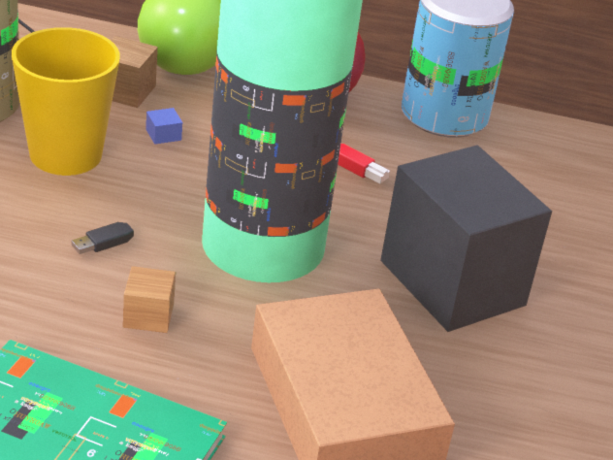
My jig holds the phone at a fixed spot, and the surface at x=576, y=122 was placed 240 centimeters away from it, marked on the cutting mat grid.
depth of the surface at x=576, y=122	240 centimeters
